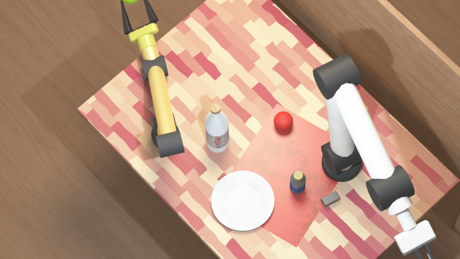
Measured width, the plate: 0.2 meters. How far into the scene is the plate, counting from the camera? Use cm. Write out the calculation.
True size ≈ 20.0 cm (your figure)
Edge pixels: (221, 179), (264, 222)
Size in pixels = √((264 - 221)² + (222 - 179)²) = 61 px
Focal length ≈ 1500 px
Depth = focal length · true size / size in pixels = 1500 · 20.0 / 61 = 491.8 cm
